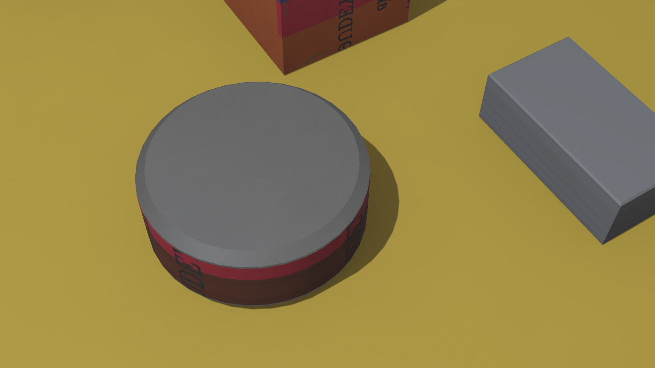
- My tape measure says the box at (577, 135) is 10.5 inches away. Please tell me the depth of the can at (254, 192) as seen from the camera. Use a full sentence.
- The camera sees the can at (254, 192) at a depth of 9.6 inches.
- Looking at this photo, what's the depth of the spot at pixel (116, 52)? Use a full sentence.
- The depth of the spot at pixel (116, 52) is 12.5 inches.
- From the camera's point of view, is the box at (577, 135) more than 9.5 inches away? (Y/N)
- Y
